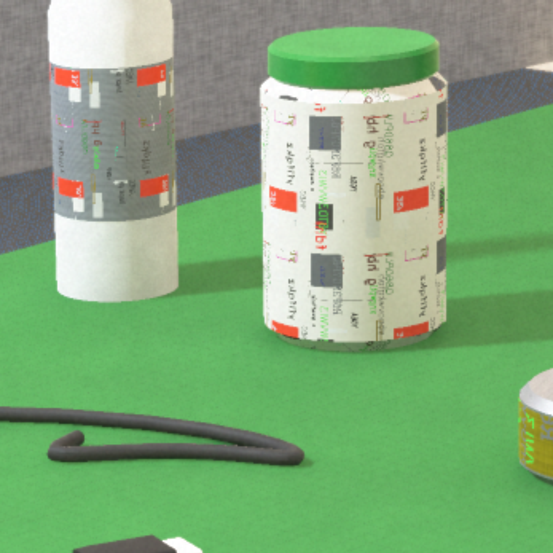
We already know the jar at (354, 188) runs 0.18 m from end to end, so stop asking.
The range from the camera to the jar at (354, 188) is 2.06 m.
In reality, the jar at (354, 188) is 0.1 m wide.
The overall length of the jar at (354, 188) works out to 0.18 m.
